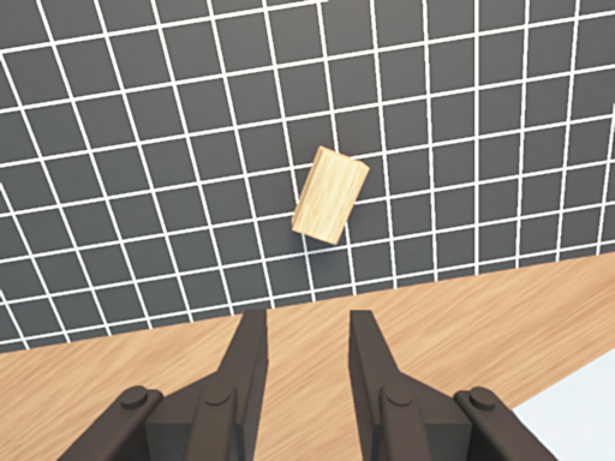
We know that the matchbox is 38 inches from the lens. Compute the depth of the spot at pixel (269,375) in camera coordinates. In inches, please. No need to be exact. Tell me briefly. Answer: 13 inches, roughly.
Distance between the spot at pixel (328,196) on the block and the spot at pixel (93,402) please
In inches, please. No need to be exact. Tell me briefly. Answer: Looks like 11 inches.
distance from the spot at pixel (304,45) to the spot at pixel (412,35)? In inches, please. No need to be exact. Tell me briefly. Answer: approx 3 inches
